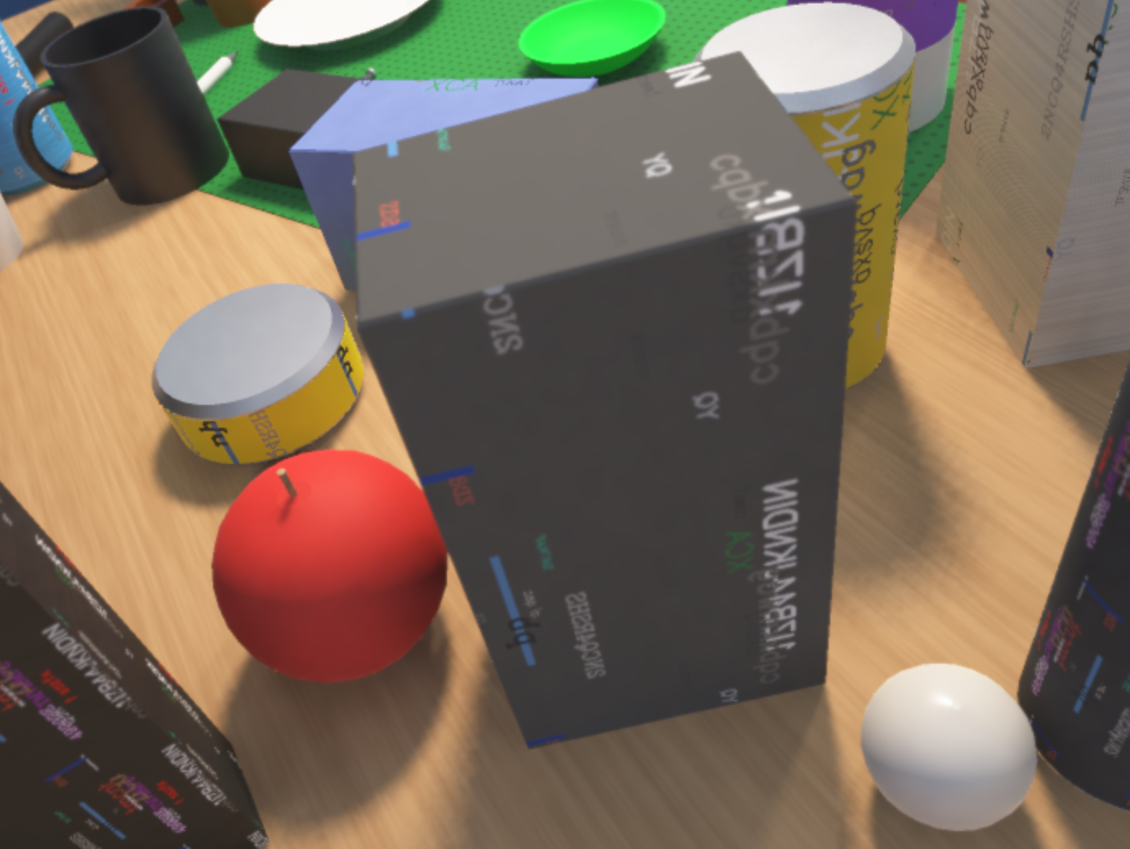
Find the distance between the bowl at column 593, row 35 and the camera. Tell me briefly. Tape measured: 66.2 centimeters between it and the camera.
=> It's 66.2 centimeters.
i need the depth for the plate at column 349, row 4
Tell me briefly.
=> 80.8 centimeters from the camera.
